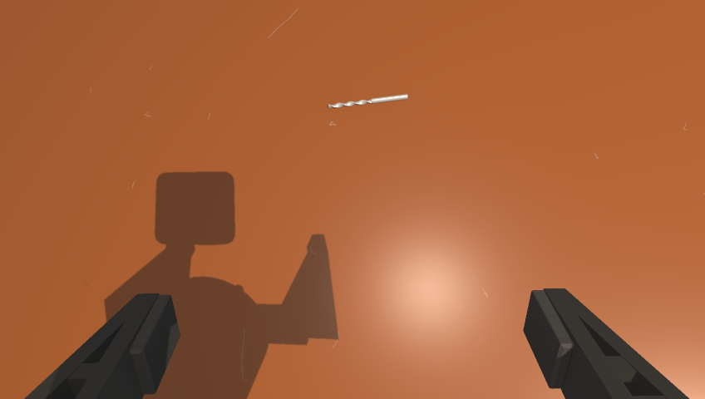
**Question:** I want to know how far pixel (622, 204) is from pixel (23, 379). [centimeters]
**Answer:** 37.8 cm

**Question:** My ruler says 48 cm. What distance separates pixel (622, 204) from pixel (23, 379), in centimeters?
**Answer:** 48 cm

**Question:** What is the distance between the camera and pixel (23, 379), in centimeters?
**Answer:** 38.6 cm

